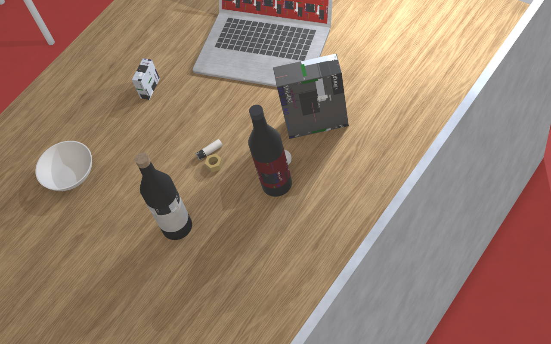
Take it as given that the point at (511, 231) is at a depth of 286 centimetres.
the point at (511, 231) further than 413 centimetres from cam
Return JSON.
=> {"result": false}
